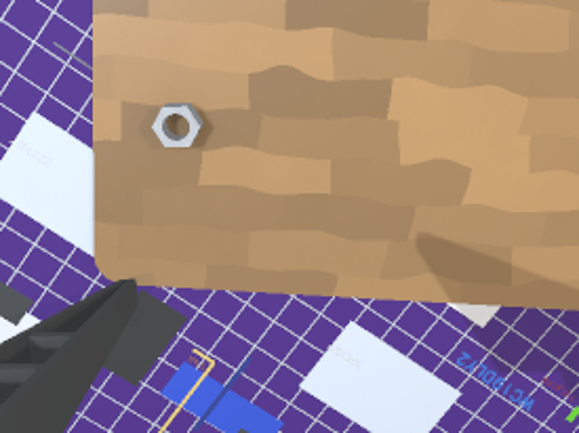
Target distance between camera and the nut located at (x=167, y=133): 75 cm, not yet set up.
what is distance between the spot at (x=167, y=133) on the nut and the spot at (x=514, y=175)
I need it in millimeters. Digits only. 141
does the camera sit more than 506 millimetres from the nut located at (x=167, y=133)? no
